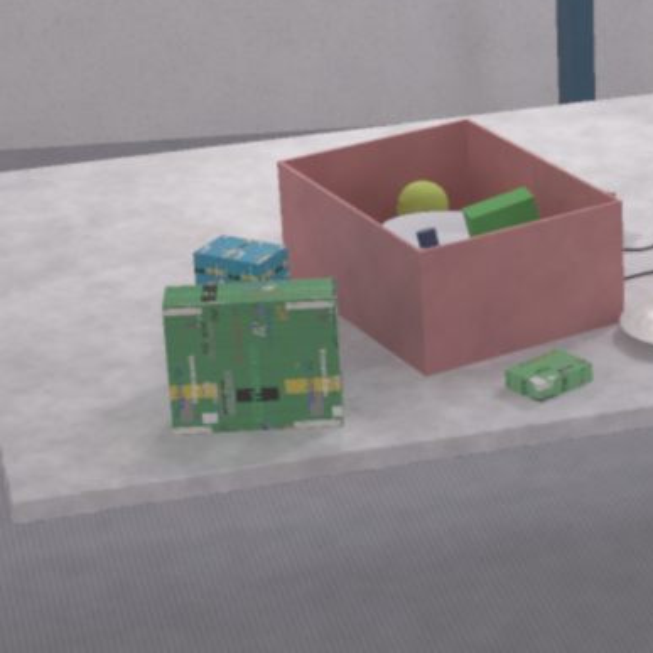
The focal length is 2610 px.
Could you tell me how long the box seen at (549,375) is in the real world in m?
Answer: Roughly 0.1 meters
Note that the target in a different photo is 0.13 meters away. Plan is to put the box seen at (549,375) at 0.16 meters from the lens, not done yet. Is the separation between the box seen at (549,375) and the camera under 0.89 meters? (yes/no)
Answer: No
